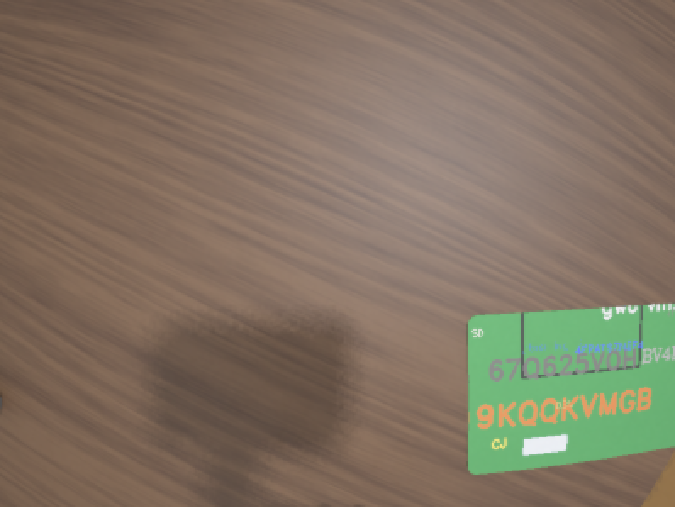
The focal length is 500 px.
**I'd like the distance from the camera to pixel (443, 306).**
Estimated at 151 mm.

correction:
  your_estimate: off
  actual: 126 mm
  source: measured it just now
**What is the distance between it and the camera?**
126 mm, as you mentioned.

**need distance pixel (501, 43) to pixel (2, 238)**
I get 157 mm.

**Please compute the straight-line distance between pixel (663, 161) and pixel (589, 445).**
Straight line: 84 mm.

